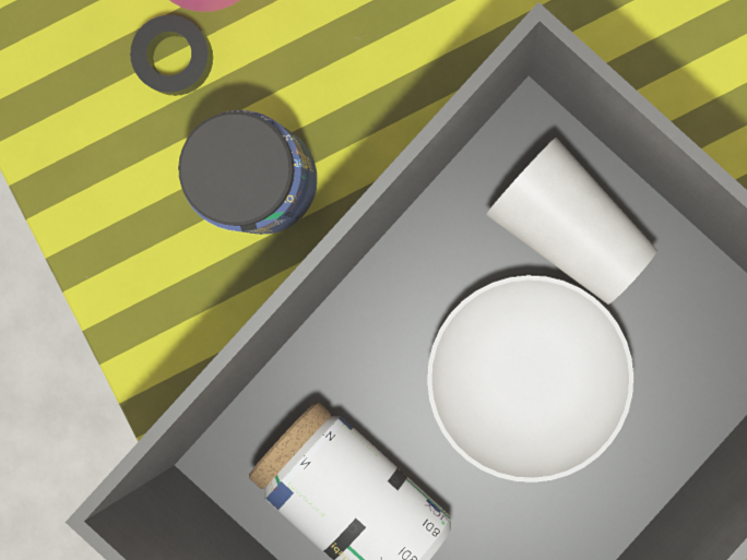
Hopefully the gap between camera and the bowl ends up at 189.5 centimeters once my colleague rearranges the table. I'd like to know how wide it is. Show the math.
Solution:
Depth ≈ 93.9 cm
Edge pixels: (457, 306), (603, 451)
Apparent size = √((603 − 457)² + (451 − 306)²) = 206 px
Focal length ≈ 1330 px
Real size = depth × apparent size / focal length = 93.9 × 206 / 1330 = 14.5 cm
